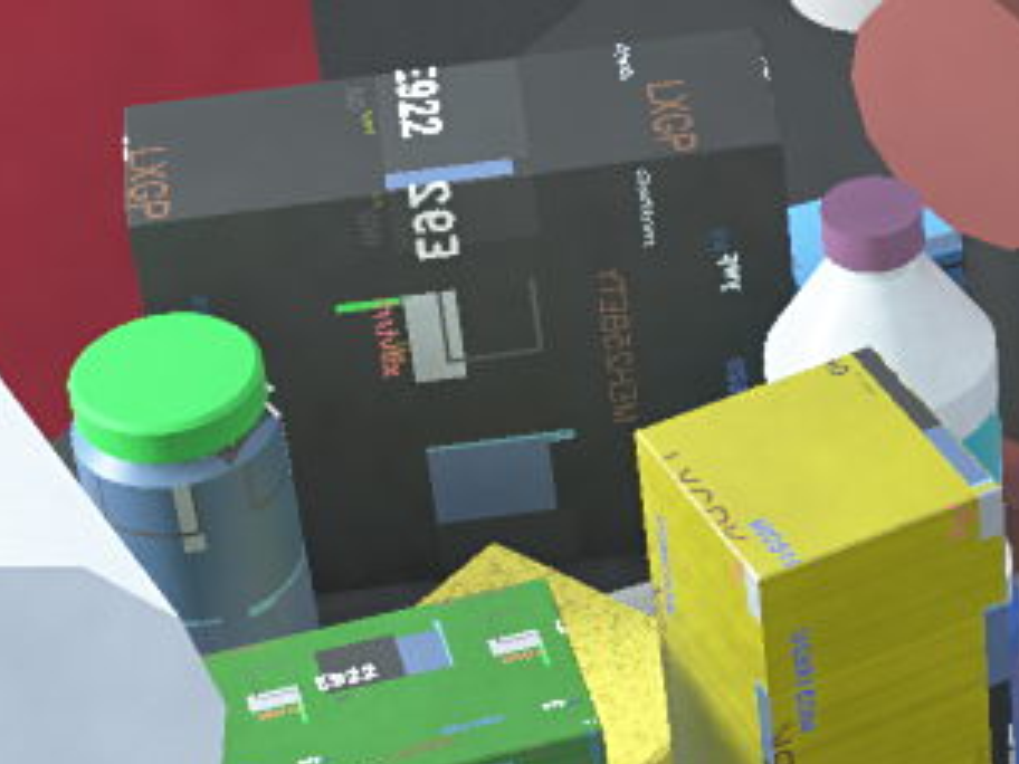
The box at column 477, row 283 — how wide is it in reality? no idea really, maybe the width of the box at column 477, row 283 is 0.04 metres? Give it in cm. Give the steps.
Depth ≈ 138.7 cm
Opposite edges: (261, 345), (793, 277)
Size in pixels = √((793 - 261)² + (345 - 277)²) = 536 px
Focal length ≈ 4480 px
Real size = depth × size in pixels / focal length = 138.7 × 536 / 4480 = 16.6 cm
